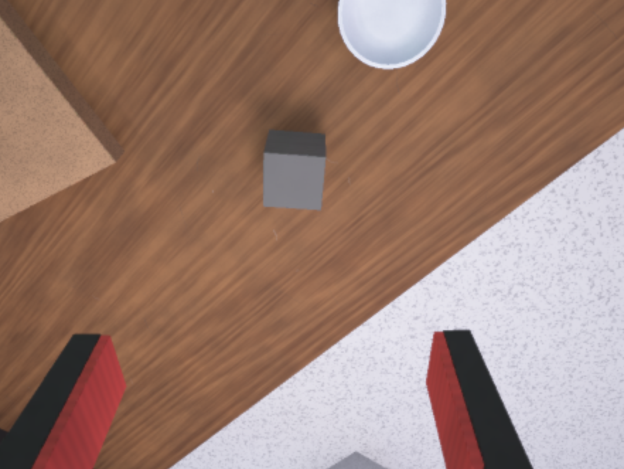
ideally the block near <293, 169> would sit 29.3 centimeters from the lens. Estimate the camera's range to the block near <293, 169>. Roughly 39 centimeters
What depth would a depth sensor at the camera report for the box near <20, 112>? Roughly 39.5 centimeters
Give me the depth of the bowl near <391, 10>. Roughly 36.5 centimeters
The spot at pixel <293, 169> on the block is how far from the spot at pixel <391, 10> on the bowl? Roughly 14.1 centimeters
